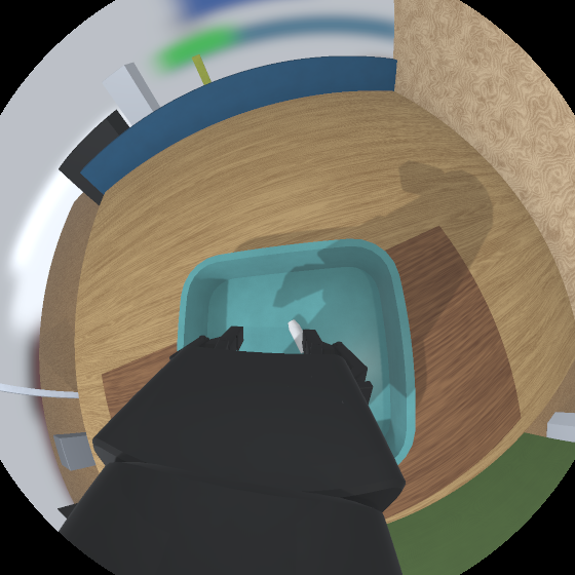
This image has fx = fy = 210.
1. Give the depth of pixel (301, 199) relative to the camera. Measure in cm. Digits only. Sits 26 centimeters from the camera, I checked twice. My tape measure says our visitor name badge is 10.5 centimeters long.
26
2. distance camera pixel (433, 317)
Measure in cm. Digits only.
18.3
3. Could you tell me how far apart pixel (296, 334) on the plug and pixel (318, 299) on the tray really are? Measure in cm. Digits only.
4.4
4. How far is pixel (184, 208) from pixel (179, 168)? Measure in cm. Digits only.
14.7
